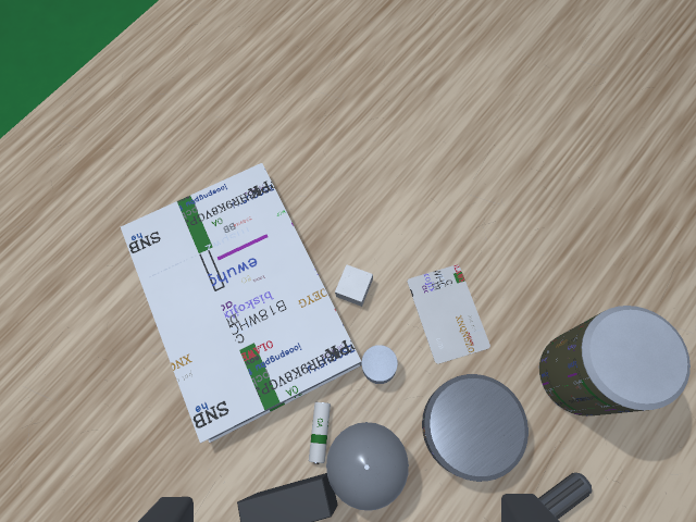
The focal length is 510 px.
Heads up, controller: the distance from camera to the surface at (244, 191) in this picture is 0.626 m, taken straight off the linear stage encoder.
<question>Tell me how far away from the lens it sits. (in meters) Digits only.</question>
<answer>0.626</answer>
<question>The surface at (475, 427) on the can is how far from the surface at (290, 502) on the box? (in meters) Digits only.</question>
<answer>0.194</answer>
